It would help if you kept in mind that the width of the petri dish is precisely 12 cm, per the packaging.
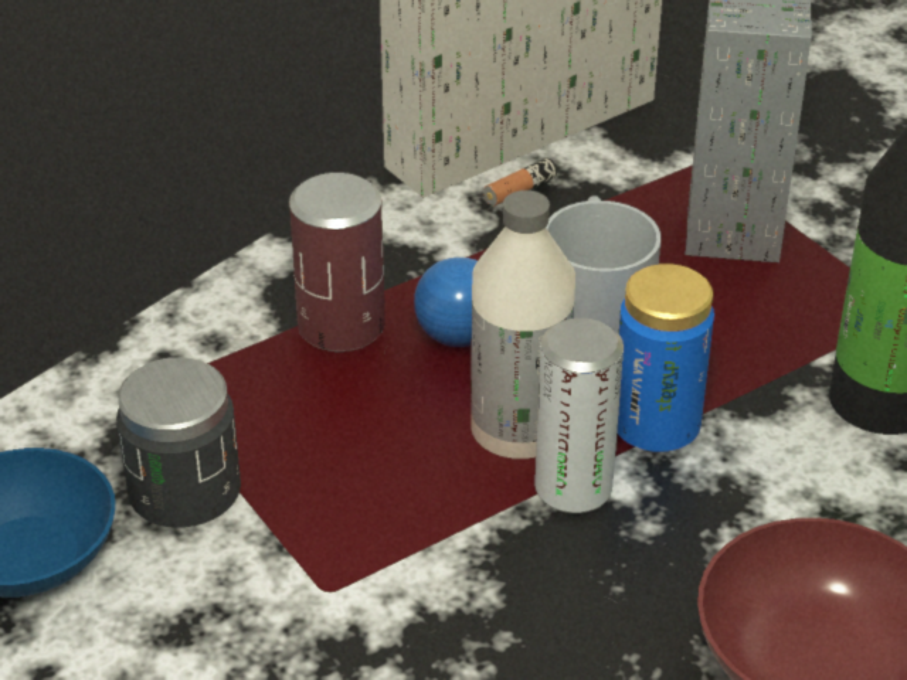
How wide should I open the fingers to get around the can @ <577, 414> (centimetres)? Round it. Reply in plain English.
The can @ <577, 414> measures 5 cm across.
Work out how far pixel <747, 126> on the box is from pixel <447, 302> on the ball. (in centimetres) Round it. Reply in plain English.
The 3D distance between pixel <747, 126> on the box and pixel <447, 302> on the ball comes to 27 cm.
